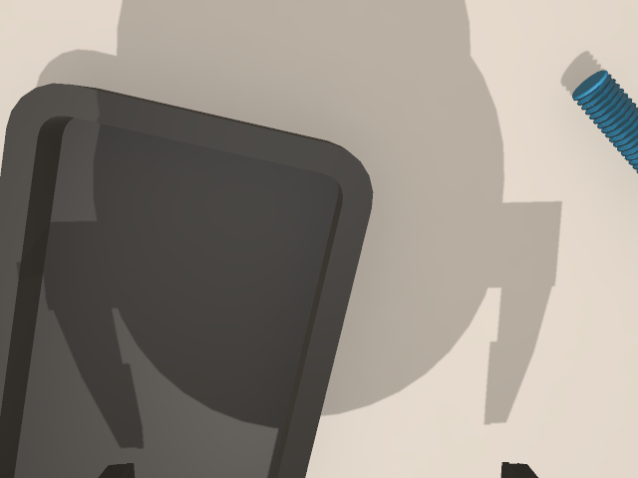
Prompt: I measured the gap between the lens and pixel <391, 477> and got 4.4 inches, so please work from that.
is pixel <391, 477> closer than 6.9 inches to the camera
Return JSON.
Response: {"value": true}

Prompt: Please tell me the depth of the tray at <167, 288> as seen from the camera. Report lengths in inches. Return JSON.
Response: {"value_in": 3.9}

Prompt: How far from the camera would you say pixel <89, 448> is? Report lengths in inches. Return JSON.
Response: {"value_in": 4.2}

